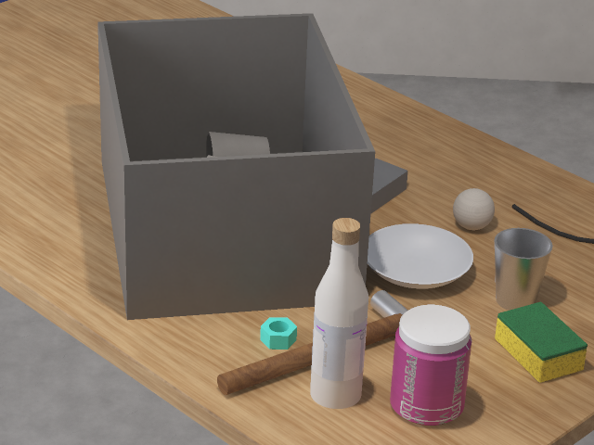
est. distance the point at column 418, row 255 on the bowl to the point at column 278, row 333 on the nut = 0.3 m
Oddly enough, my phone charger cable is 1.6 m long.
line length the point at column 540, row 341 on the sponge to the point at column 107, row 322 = 0.5 m
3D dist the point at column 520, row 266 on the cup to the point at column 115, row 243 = 0.5 m
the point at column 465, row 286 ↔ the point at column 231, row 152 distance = 0.4 m
